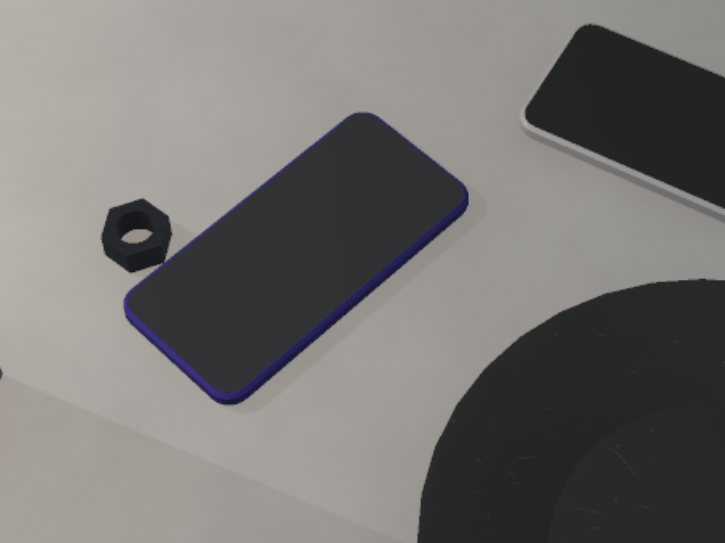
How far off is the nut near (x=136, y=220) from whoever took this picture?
0.789m.
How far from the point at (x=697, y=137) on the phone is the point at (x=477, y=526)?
0.211m.
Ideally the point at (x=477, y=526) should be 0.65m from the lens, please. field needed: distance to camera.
0.703m.
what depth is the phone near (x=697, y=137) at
0.805m.
